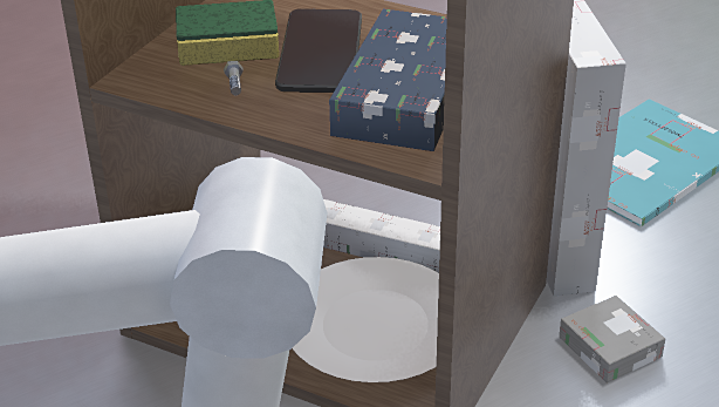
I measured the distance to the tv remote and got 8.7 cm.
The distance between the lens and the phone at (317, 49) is 117 cm.
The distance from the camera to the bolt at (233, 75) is 113 cm.
